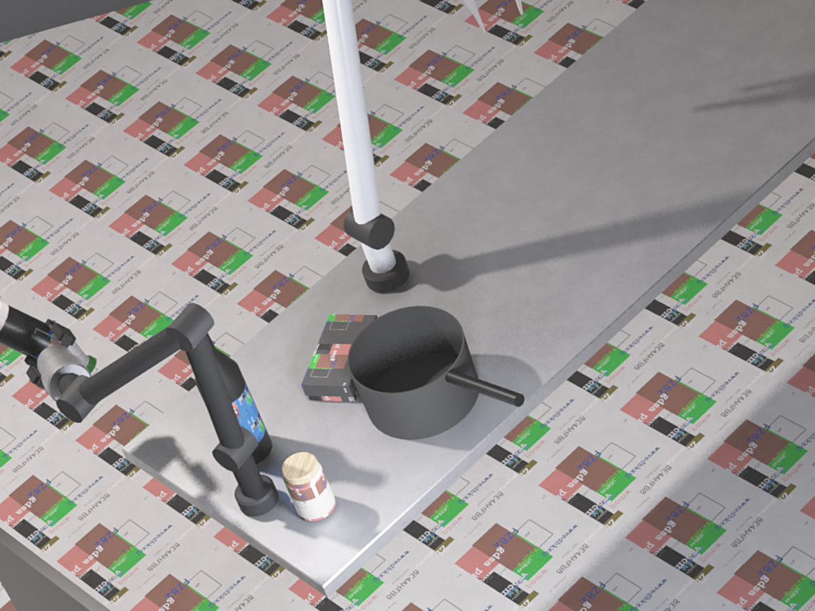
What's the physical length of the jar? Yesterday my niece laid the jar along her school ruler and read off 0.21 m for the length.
0.21 m
